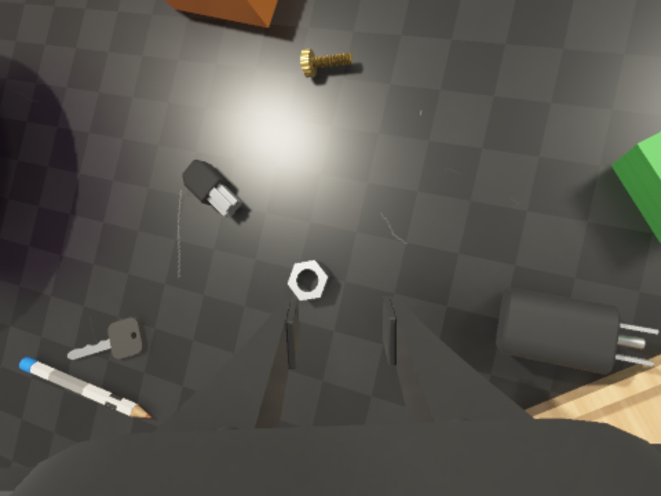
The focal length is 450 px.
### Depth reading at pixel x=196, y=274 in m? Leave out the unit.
0.268

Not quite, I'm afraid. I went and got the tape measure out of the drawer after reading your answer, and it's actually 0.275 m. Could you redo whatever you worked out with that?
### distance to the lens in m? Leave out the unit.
0.275

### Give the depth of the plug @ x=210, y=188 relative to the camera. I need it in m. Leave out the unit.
0.261

